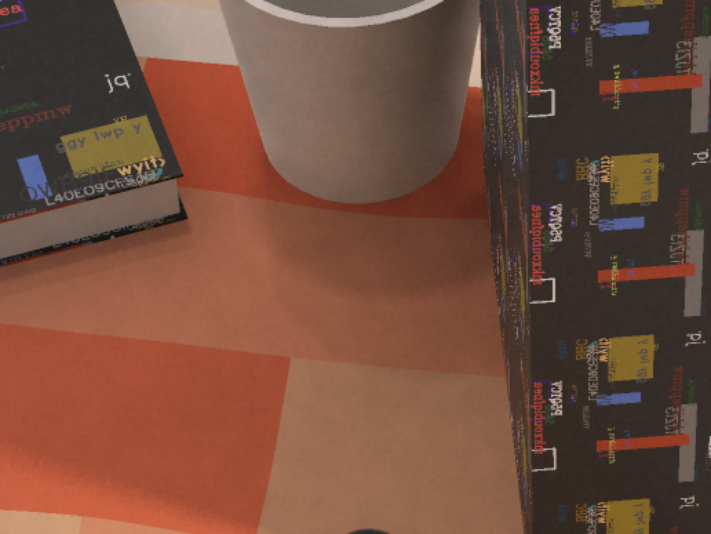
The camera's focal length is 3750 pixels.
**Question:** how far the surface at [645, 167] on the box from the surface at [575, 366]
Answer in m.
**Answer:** Roughly 0.064 meters in a straight line.

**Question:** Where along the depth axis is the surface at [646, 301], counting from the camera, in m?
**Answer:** Close to 0.813 meters.

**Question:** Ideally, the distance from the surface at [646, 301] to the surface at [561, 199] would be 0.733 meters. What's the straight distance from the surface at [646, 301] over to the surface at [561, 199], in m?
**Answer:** Around 0.039 meters.

